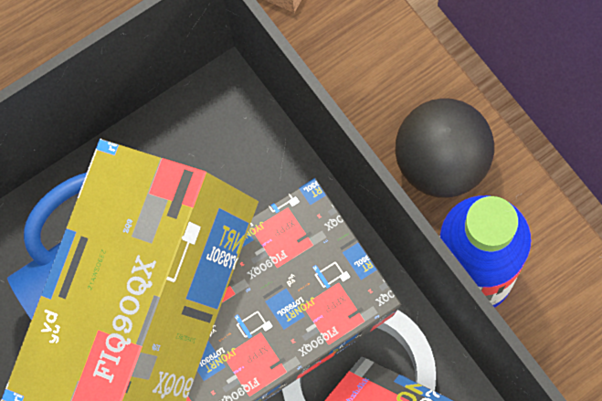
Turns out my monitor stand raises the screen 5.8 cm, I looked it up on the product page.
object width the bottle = 4.8 cm
